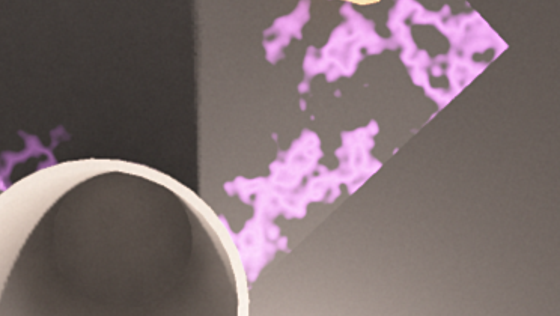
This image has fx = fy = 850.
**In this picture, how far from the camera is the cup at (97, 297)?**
Roughly 32.6 cm.

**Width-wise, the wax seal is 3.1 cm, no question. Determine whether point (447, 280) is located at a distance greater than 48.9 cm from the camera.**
No.

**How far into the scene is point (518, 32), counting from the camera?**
Roughly 33.4 cm.

